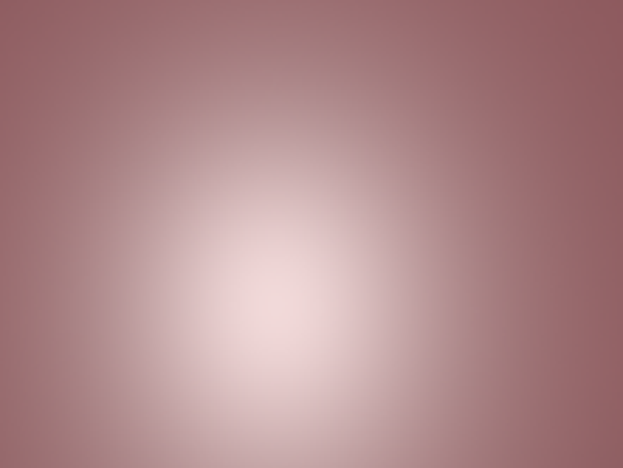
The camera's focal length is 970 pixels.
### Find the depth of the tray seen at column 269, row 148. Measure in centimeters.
I'd estimate 12.5 centimeters.

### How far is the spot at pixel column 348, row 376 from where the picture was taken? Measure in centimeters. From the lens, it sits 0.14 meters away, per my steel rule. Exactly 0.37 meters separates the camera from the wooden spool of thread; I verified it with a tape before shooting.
From what you told me, 14 centimeters.

